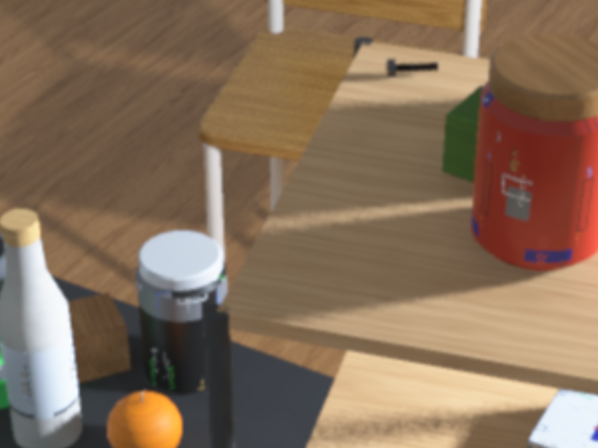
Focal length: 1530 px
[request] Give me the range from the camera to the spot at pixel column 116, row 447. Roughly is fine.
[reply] Around 133 centimetres.
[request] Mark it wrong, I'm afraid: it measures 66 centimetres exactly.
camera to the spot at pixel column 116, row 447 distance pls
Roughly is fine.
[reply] You said it's 66 centimetres.
